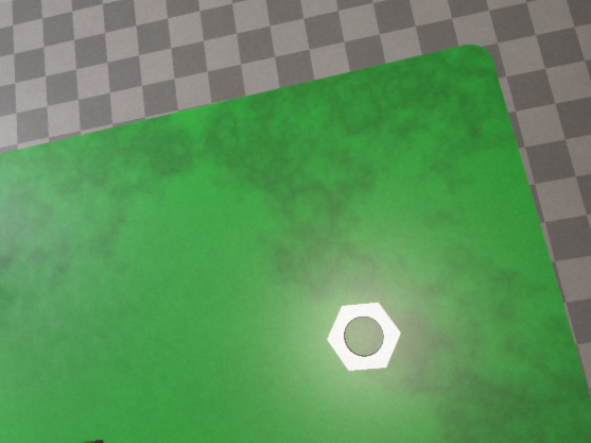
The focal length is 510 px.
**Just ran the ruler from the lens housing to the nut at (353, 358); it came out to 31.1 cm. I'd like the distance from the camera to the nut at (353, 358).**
Depth: 31.1 cm.

